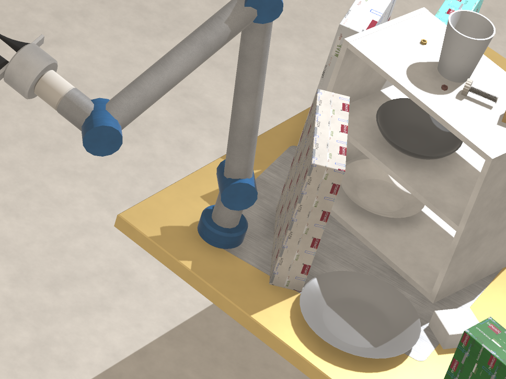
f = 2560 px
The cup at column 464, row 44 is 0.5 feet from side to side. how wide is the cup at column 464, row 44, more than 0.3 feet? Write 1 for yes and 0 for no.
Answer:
1
